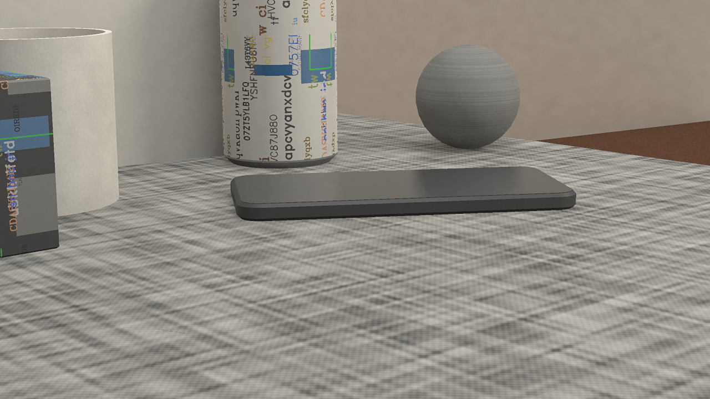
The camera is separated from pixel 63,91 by 565 mm.
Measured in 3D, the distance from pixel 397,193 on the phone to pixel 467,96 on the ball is 162 mm.
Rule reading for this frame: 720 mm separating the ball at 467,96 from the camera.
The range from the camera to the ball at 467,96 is 720 mm.
